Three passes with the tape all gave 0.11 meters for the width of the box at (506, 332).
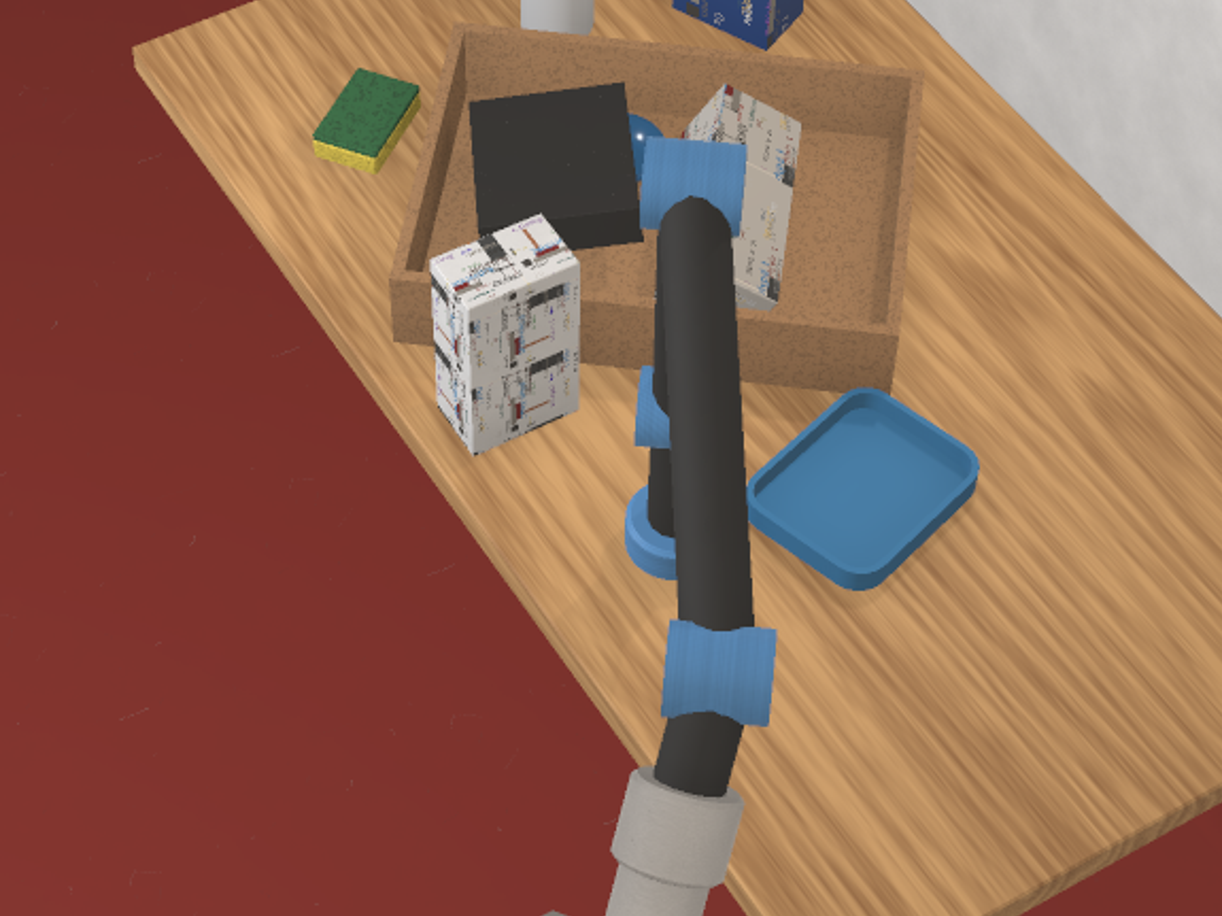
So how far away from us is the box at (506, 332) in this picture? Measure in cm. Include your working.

Actual span ≈ 11.0 cm (given)
Edges: (434, 338), (578, 331)
Span in the image = √((578 − 434)² + (338 − 331)²) = 144 px
Focal length ≈ 2760 px
Distance from the camera = focal length × actual span ÷ span in the image = 2760 × 11.0 ÷ 144 = 210.8 cm
